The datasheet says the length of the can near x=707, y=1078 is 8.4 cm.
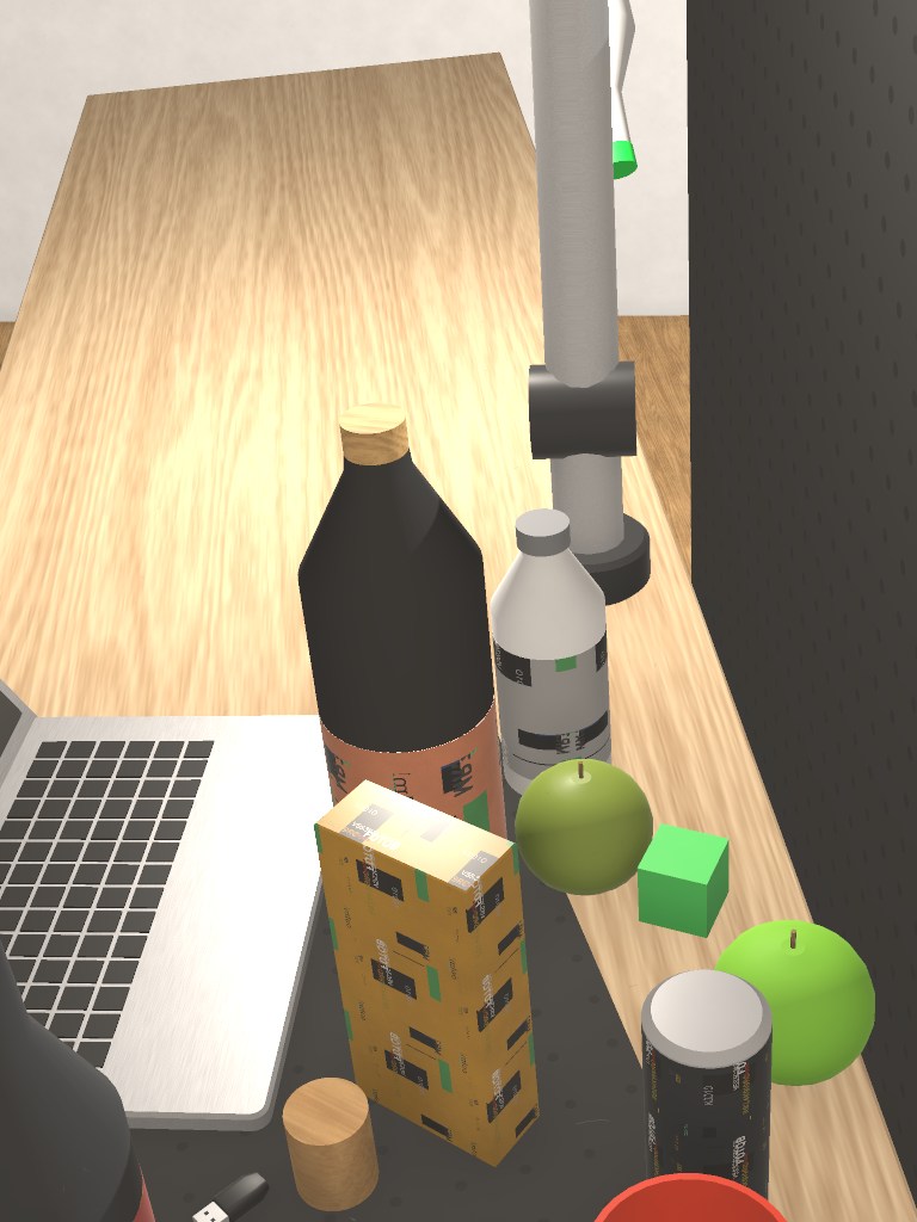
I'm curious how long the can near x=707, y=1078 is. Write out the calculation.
Physical size ≈ 8.4 cm, as given
No estimate is needed, so the answer is 8.4 cm.
